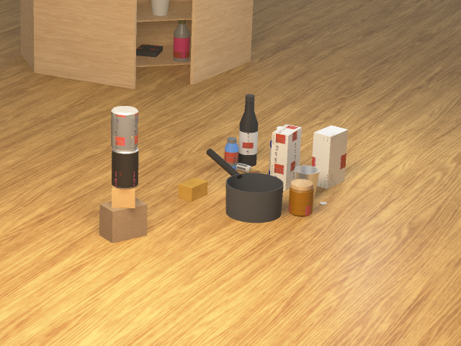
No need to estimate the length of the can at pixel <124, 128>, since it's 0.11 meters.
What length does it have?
0.11 meters
